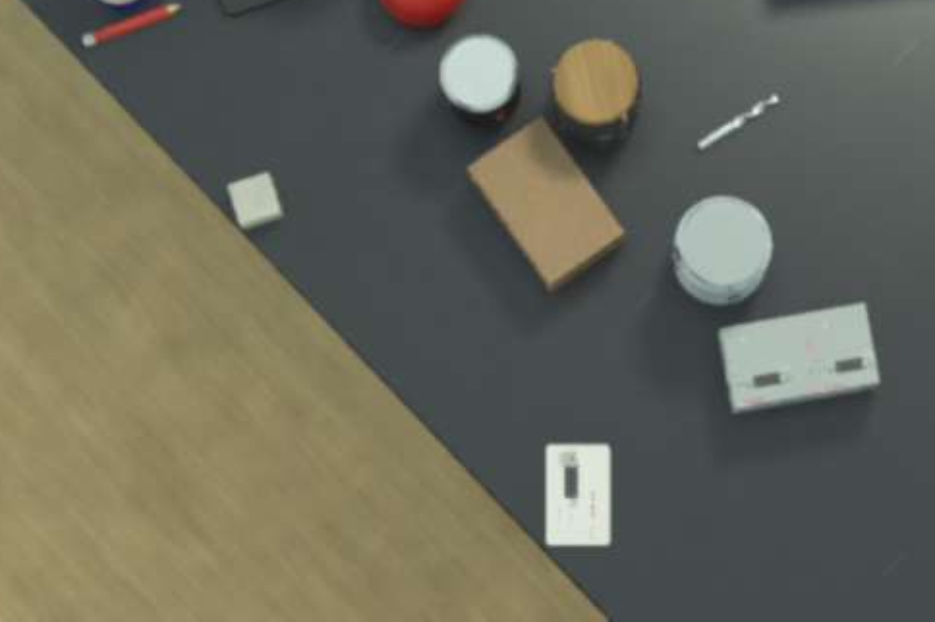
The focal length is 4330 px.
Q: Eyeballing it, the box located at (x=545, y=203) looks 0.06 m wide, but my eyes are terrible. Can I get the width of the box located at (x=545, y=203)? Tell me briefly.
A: The box located at (x=545, y=203): about 0.08 m.
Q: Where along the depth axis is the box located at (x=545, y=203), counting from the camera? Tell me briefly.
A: I'd say 3.7 m.
